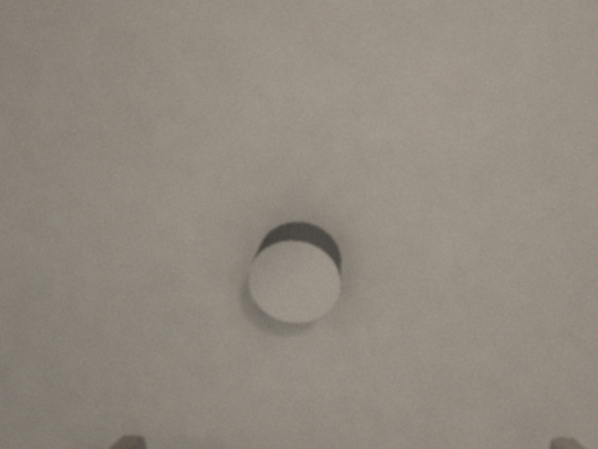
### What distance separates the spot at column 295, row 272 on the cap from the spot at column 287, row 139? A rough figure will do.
The direct distance between the spot at column 295, row 272 on the cap and the spot at column 287, row 139 works out to 2in.

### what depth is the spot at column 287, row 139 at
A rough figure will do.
The camera sees the spot at column 287, row 139 at a depth of 8in.

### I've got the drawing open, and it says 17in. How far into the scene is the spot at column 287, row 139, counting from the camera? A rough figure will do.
The spot at column 287, row 139 has a depth from the camera of 17in.

